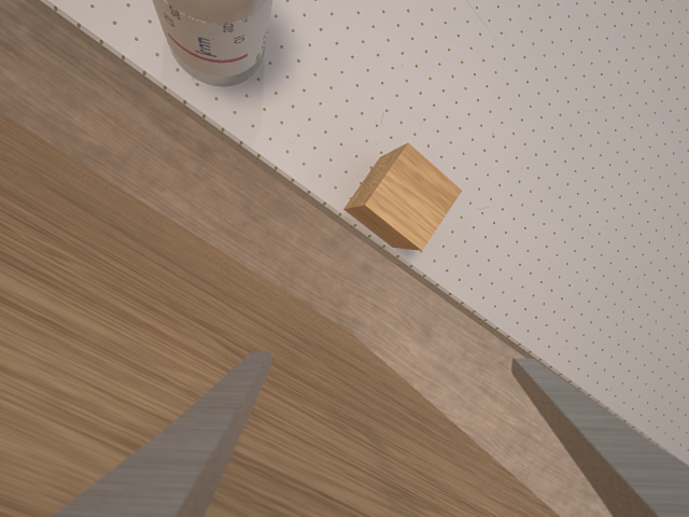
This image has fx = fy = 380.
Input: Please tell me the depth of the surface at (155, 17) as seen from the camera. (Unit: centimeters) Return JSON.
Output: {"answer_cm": 20.6}
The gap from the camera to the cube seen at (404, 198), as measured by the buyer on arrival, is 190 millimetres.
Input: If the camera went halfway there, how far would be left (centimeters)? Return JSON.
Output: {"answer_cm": 9.5}
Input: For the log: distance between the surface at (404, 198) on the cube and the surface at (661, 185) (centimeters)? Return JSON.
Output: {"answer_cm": 23.3}
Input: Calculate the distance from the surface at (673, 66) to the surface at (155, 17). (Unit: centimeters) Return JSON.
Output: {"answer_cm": 35.2}
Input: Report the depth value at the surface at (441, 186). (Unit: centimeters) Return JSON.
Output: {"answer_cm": 19.5}
